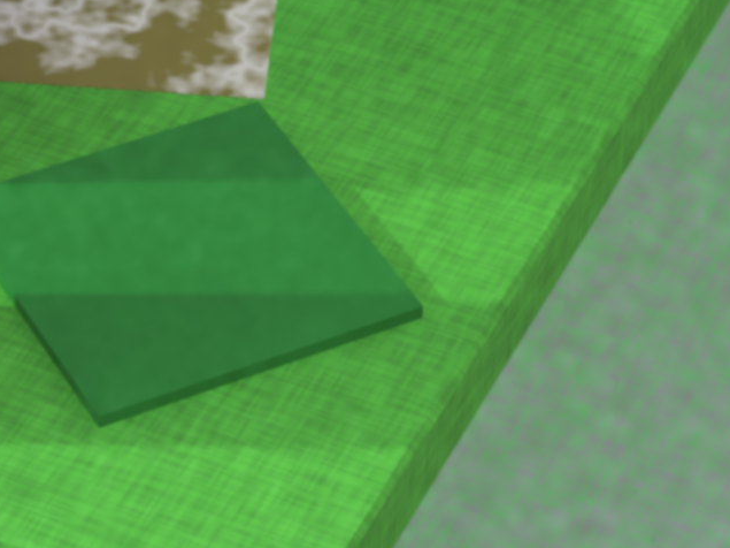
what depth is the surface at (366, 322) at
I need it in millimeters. 1116
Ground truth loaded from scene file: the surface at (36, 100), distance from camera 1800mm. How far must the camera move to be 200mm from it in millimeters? 1600
